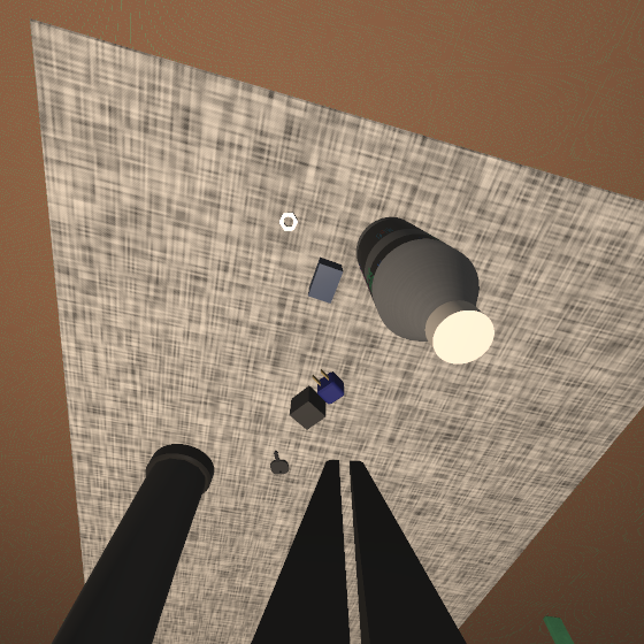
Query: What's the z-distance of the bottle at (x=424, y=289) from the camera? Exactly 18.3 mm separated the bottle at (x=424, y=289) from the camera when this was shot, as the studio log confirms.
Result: It looks closer to 18.3 cm, so I'd double-check that 18.3 mm.
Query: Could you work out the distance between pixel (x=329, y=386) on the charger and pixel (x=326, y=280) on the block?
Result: 12.9 cm
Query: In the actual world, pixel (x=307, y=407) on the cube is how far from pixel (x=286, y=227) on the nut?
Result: It's about 20.7 cm.
